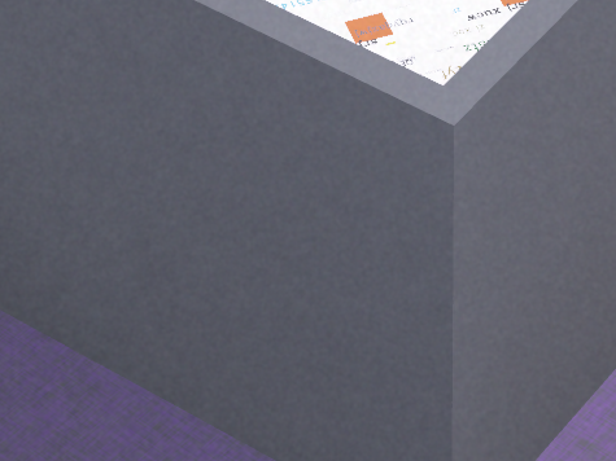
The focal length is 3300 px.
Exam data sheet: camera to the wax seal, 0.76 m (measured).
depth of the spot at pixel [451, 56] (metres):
1.33
